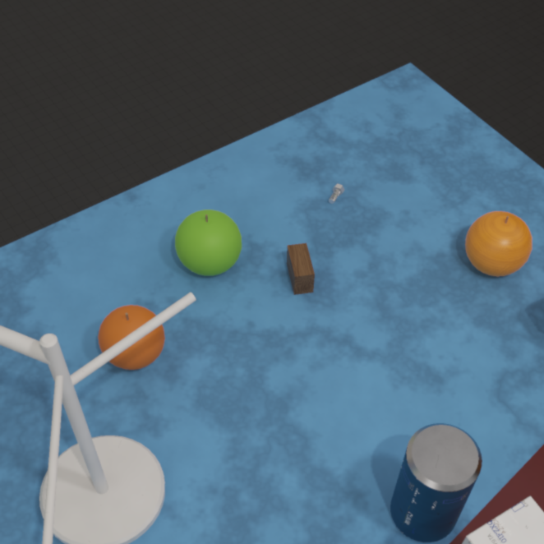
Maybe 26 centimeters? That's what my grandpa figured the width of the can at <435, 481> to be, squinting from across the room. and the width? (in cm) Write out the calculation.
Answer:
Distance from the camera ≈ 72.4 cm
Endpoints: (400, 471), (469, 494)
Size in the image = √((469 - 400)² + (494 - 471)²) = 73 px
Focal length ≈ 830 px
True size = distance from the camera × size in the image / focal length = 72.4 × 73 / 830 = 6.4 cm
